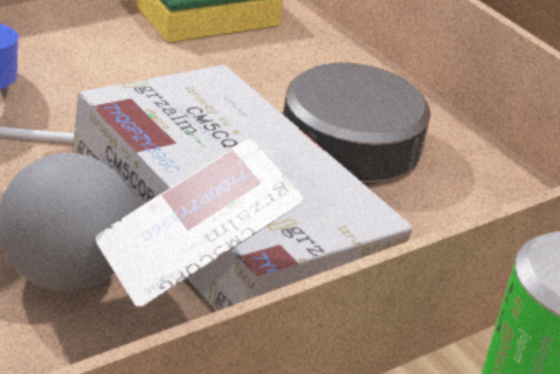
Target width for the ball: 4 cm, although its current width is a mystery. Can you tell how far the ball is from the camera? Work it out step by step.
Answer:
Actual size ≈ 5.1 cm
Edge pixels: (0, 200), (99, 233)
Apparent size = sqrt((99 - 0)^2 + (233 - 200)^2) = 104 px
Focal length ≈ 1230 px
Distance = focal length * actual size / apparent size = 1230 * 5.1 / 104 = 60.3 cm
